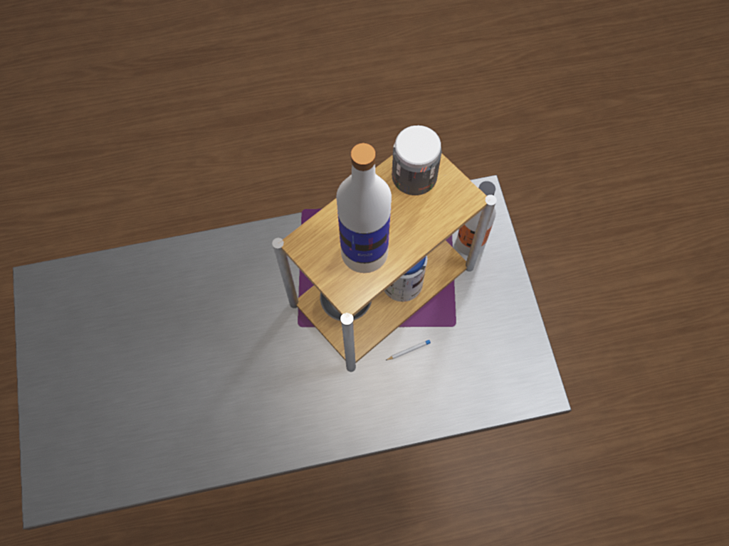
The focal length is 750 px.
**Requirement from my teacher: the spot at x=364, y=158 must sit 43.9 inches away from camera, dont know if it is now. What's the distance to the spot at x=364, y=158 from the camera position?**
36.7 inches or so.

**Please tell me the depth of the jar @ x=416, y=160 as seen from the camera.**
It's about 45.6 inches away.

